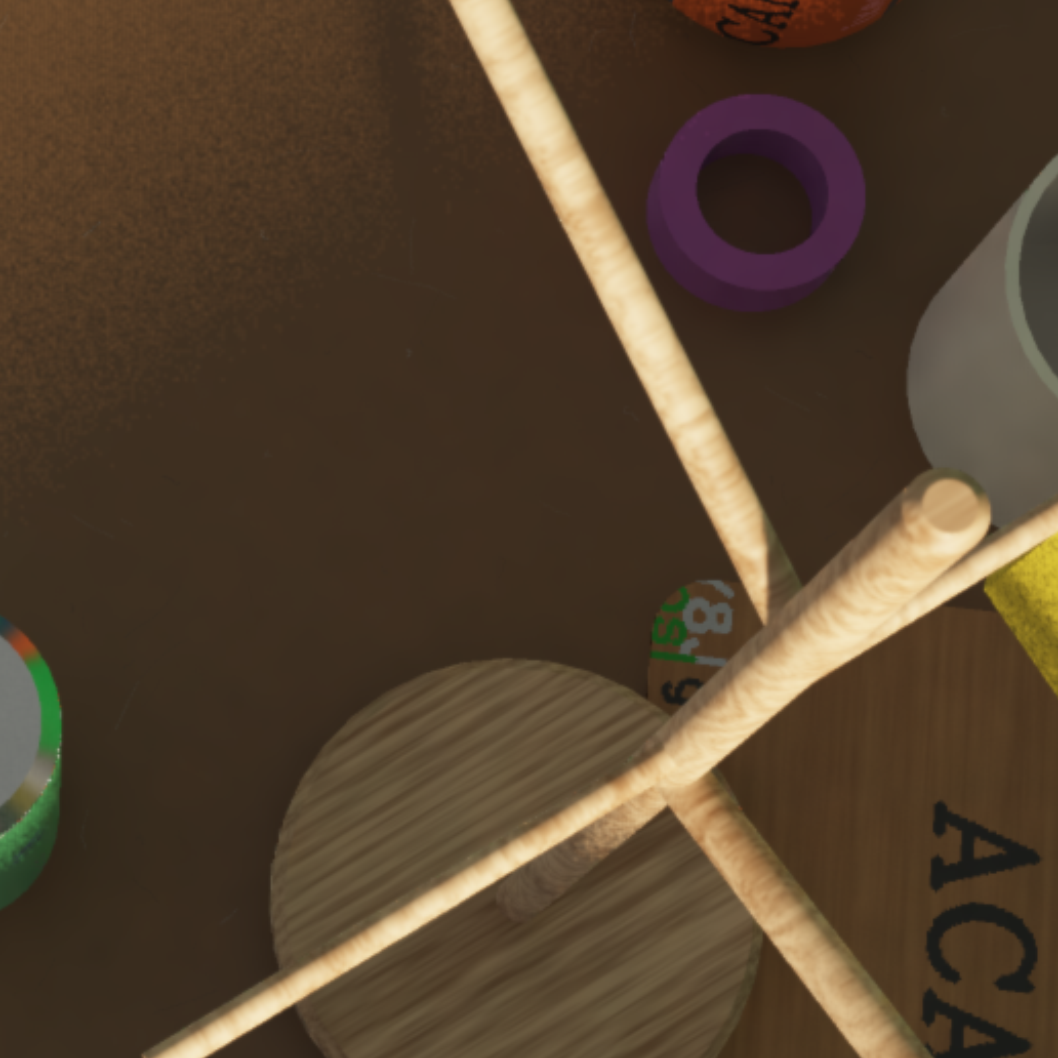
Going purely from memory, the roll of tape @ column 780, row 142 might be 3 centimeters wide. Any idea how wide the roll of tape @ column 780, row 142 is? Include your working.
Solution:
Depth ≈ 86.9 cm
Endpoints: (666, 150), (842, 255)
Size in the image = √((842 − 666)² + (255 − 150)²) = 205 px
Focal length ≈ 3590 px
Physical size = depth × size in the image ÷ focal length = 86.9 × 205 ÷ 3590 = 5.0 cm
